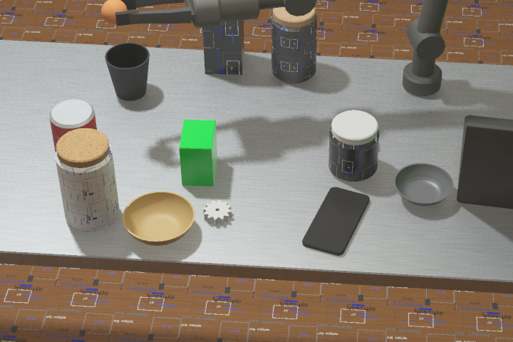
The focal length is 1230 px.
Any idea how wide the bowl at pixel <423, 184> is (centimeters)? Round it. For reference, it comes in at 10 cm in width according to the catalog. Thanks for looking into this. 10 cm
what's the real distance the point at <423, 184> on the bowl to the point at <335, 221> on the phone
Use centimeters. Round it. It comes to 18 cm.
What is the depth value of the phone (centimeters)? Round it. That's 206 cm.
